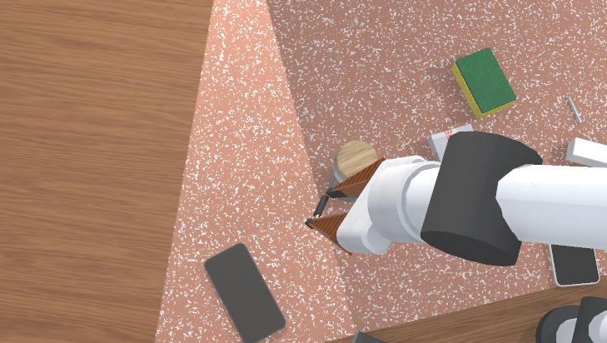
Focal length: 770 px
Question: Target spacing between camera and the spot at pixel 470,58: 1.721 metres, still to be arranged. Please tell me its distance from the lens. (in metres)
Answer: approx. 1.288 m

